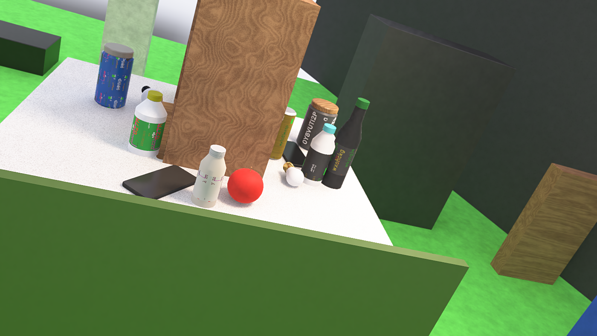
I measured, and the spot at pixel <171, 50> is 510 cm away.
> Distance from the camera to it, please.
510 cm
